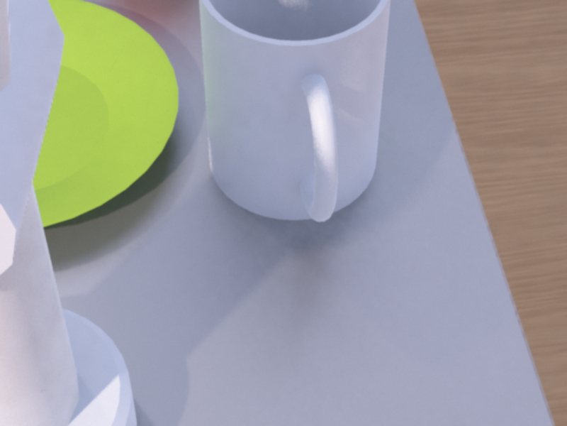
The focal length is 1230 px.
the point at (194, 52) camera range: 66.9 cm.
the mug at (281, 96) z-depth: 53 cm.
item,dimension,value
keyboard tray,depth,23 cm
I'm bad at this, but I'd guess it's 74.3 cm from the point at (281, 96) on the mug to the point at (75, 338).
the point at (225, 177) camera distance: 59.4 cm.
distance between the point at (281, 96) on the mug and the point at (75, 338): 13.5 cm.
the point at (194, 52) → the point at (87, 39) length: 5.8 cm.
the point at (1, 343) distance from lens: 41.7 cm.
